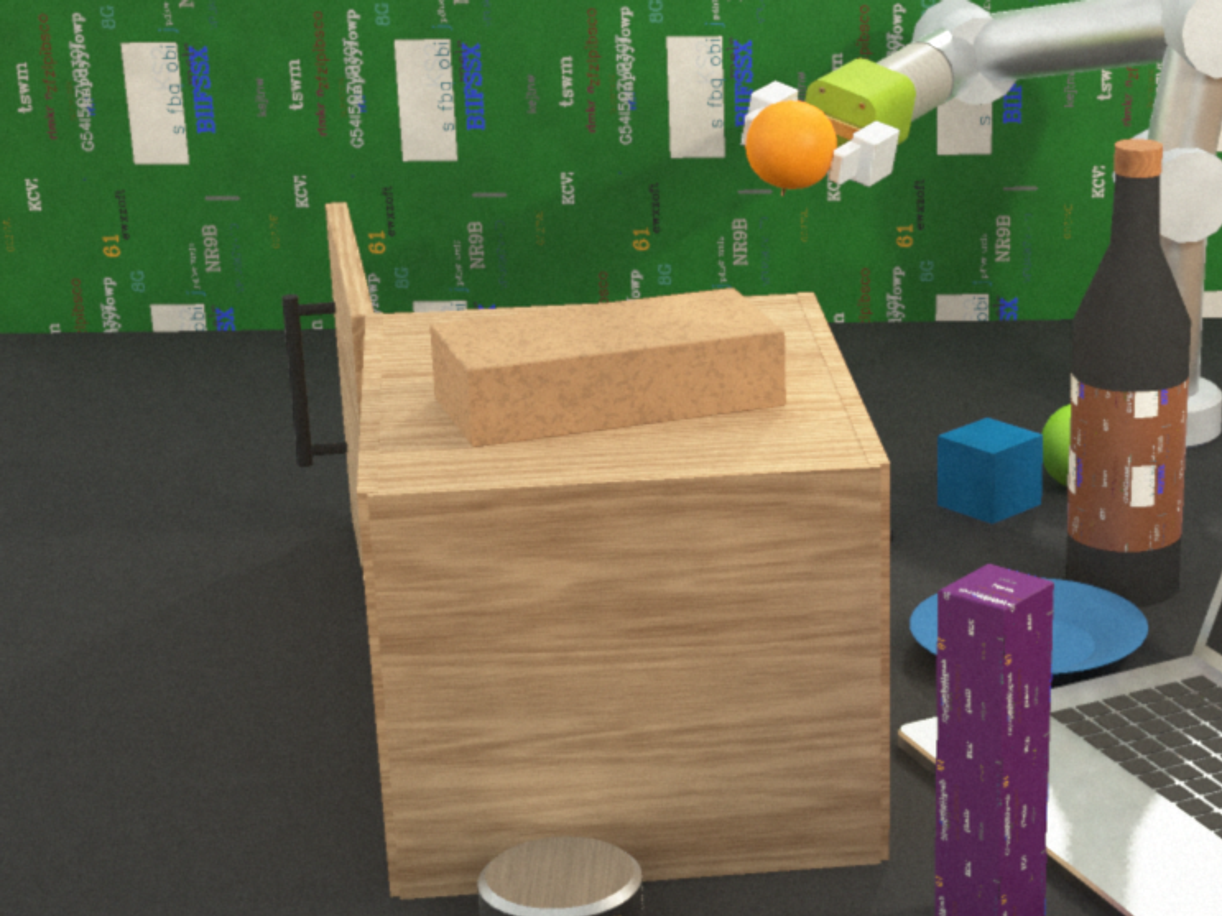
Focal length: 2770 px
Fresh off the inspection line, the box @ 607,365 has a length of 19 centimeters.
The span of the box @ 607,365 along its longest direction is 19 centimeters.
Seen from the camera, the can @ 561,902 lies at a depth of 143 centimeters.
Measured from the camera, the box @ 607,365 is 148 centimeters away.
